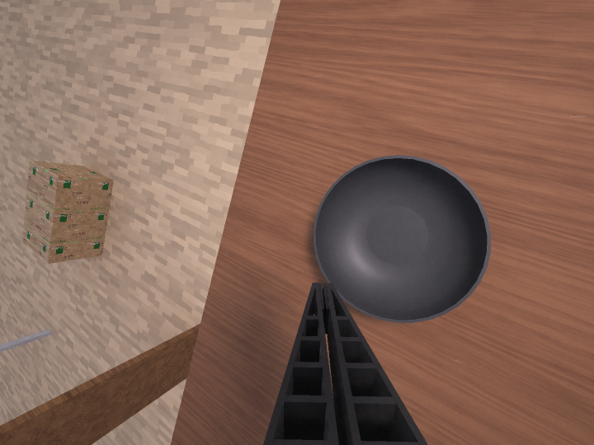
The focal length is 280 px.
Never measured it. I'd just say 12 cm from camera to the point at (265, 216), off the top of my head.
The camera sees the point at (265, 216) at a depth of 41 cm.
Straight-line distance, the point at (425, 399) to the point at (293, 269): 22 cm.
